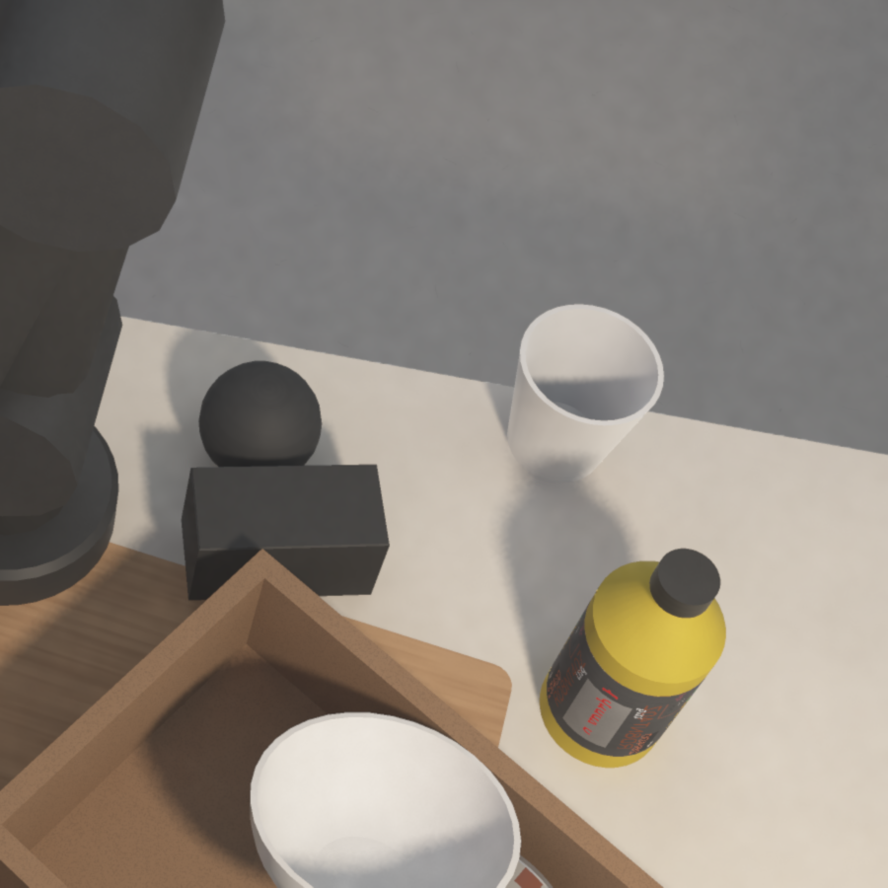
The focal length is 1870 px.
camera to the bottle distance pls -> The camera is 88.2 centimetres from the bottle.
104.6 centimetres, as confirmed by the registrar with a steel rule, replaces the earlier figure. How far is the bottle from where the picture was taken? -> That's 104.6 centimetres.
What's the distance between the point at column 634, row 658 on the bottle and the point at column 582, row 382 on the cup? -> I get 27.6 centimetres.
